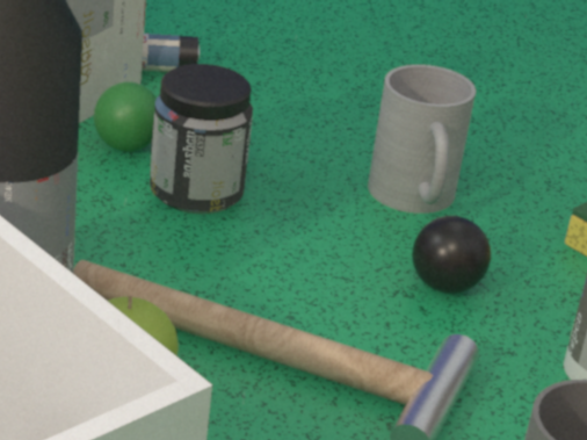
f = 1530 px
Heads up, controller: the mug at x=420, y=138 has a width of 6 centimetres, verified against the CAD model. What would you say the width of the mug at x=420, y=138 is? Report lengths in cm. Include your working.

True size = 6.0 cm (from the question)
Answer: 6.0 cm
